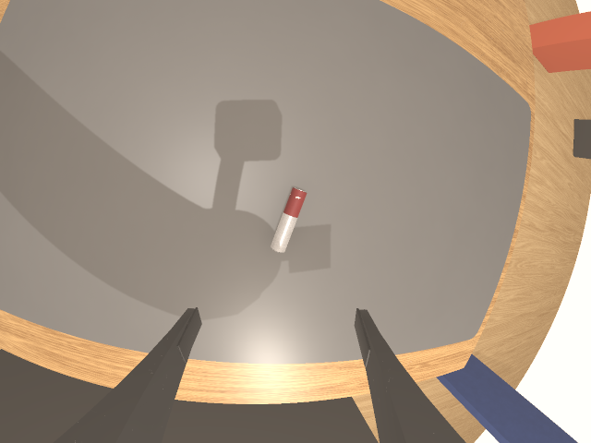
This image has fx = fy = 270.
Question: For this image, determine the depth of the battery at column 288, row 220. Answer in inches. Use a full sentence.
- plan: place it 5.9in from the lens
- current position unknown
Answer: The range from the camera to the battery at column 288, row 220 is 6.9in.

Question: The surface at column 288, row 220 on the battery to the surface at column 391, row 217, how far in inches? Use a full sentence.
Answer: A straight line from the surface at column 288, row 220 on the battery to the surface at column 391, row 217 would be 3.4in long.

